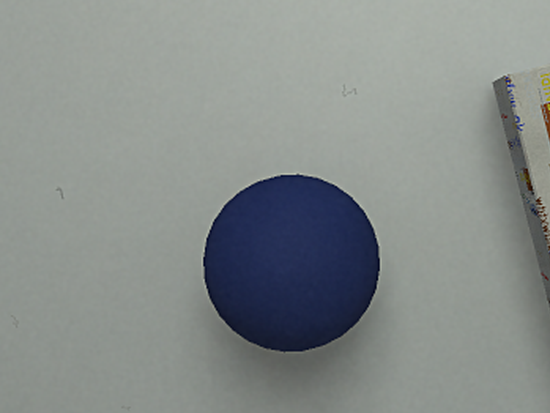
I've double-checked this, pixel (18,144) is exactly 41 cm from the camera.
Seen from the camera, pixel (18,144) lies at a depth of 41 cm.
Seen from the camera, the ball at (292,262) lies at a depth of 31.1 cm.
